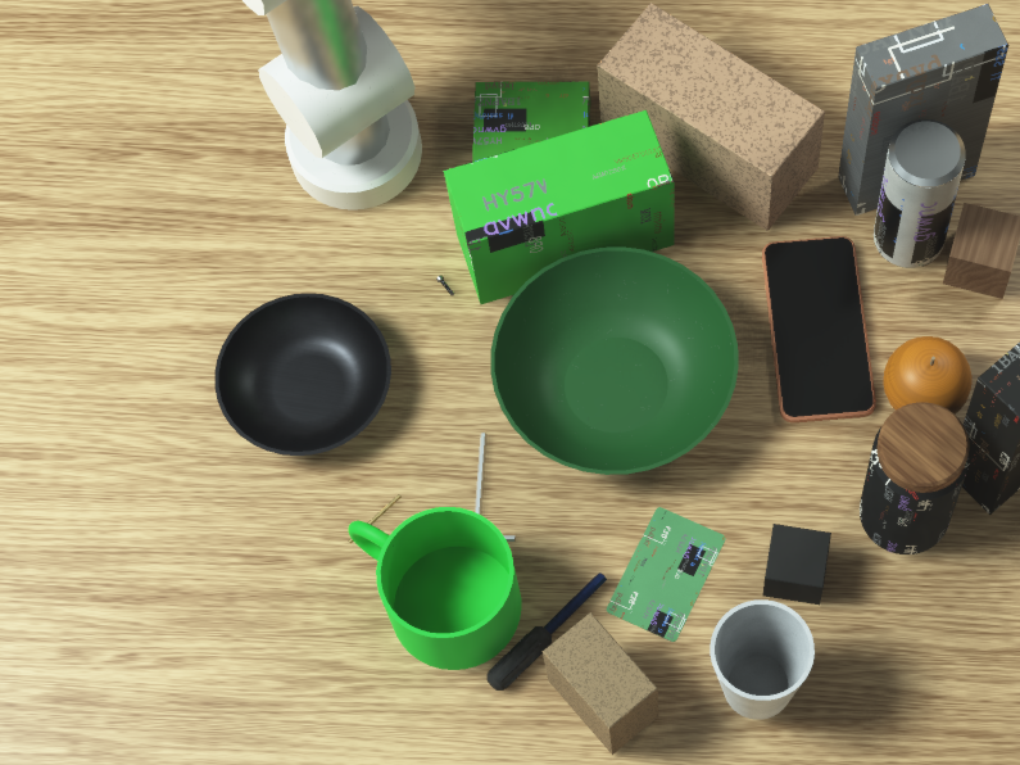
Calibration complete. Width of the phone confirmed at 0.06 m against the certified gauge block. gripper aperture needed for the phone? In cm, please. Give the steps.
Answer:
True size ~ 6.0 cm (from the question)
Answer: 6.0 cm
